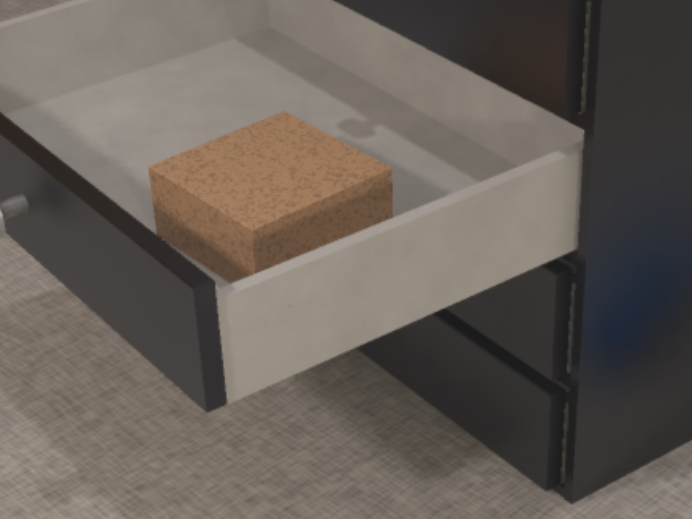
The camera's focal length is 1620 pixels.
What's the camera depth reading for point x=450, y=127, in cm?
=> 103
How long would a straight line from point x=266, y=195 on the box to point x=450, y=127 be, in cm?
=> 19.6
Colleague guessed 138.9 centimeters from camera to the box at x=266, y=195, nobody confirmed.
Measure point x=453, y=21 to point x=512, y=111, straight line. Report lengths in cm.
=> 9
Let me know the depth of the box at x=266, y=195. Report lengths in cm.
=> 87.4
